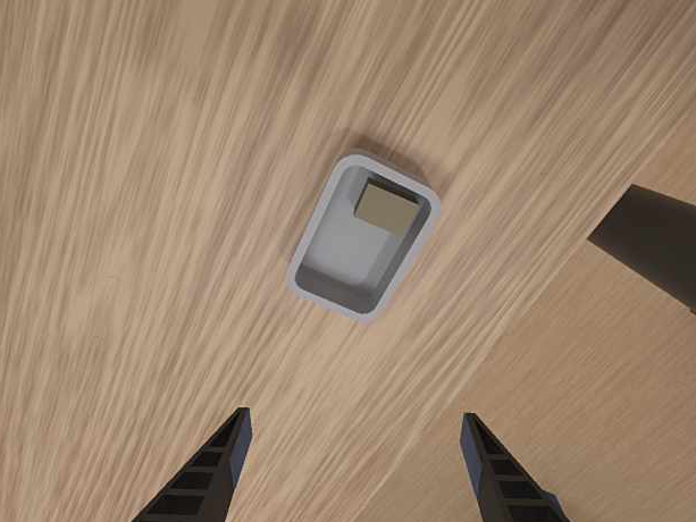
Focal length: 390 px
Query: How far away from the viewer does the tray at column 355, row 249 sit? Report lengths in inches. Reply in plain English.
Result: Maybe 12.8 inches.
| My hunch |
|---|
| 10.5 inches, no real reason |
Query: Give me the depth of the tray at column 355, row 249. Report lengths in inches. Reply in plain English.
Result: Roughly 12.8 inches.
